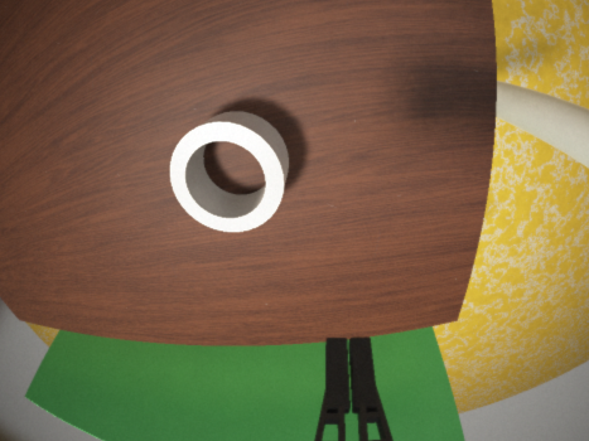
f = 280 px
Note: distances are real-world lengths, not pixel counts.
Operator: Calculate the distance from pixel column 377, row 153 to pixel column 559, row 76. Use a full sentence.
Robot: The direct distance between pixel column 377, row 153 and pixel column 559, row 76 works out to 1.384 meters.
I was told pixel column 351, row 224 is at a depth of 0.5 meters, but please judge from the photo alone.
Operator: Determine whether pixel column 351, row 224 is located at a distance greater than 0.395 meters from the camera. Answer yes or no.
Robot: No
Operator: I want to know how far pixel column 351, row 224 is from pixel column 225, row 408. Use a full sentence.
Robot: Measured in 3D, the distance from pixel column 351, row 224 to pixel column 225, row 408 is 0.528 meters.
